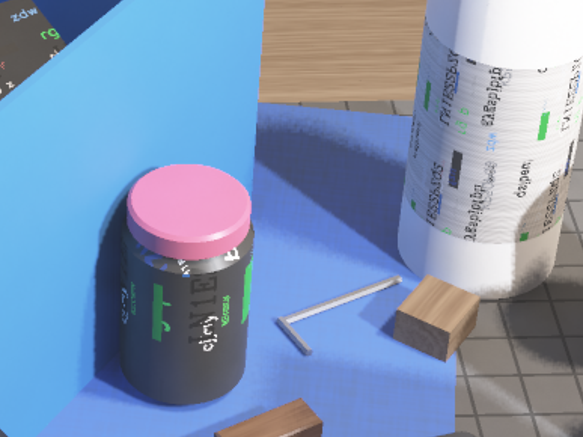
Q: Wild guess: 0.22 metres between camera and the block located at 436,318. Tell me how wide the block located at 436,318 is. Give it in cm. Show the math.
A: Depth ≈ 105.1 cm
Endpoints: (403, 302), (469, 332)
Size in the image = √((469 - 403)² + (332 - 302)²) = 72 px
Focal length ≈ 1970 px
Real size = depth × size in the image / focal length = 105.1 × 72 / 1970 = 3.8 cm
